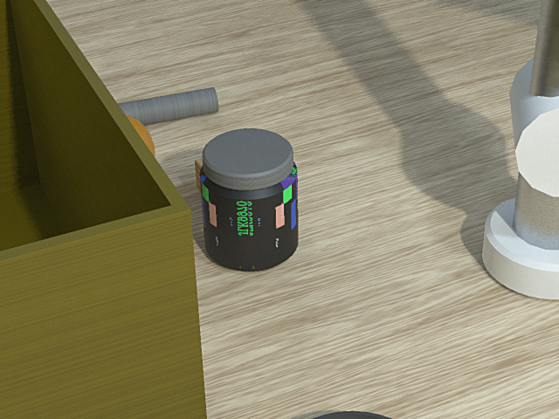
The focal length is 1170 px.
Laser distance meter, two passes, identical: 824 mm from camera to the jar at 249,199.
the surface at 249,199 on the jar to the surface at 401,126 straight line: 255 mm
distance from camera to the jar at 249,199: 824 mm
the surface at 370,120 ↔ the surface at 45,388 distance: 513 mm
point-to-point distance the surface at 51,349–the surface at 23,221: 347 mm
